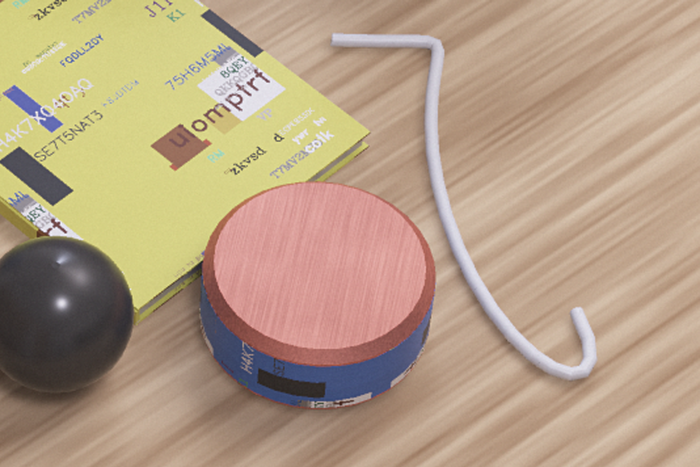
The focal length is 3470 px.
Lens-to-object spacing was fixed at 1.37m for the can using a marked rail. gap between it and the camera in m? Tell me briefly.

It's 1.37m away.

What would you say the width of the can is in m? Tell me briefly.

0.09m

